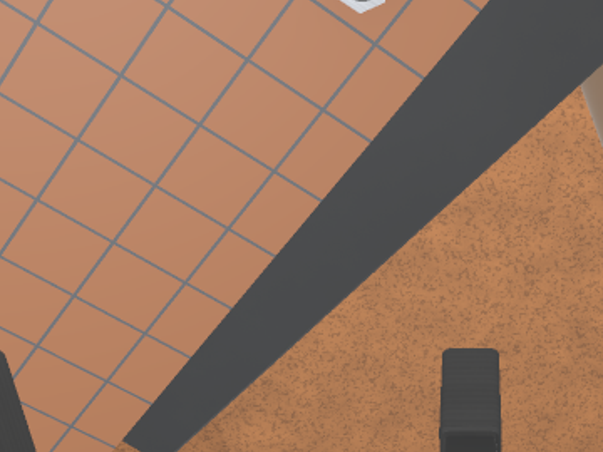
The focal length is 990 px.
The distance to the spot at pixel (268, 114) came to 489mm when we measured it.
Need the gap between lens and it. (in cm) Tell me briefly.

The distance from the camera to the spot at pixel (268, 114) is 48.9 centimeters.

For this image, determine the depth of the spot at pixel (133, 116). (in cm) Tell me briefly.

Along the camera's viewing axis, the spot at pixel (133, 116) is 49.7 centimeters out.

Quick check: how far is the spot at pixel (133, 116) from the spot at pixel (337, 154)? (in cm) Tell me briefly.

Straight-line distance, the spot at pixel (133, 116) to the spot at pixel (337, 154): 10 centimeters.

